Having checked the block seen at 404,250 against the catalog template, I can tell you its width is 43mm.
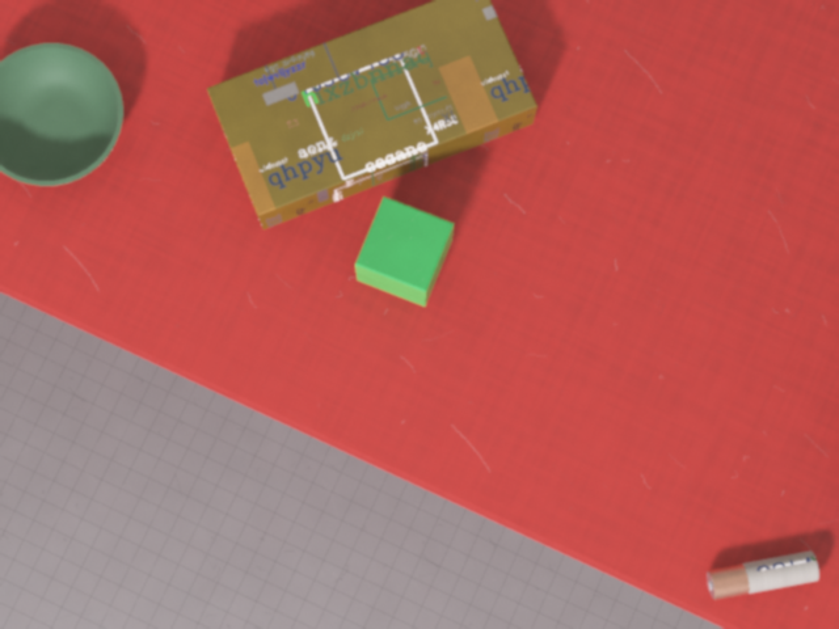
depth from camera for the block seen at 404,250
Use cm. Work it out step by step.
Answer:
Physical size = 4.3 cm (your figure)
Endpoints: (367, 236), (441, 265)
Apparent size = √((441 - 367)² + (265 - 236)²) = 79 px
Focal length ≈ 1560 px
Distance from the camera = focal length × physical size / apparent size = 1560 × 4.3 / 79 = 84.9 cm
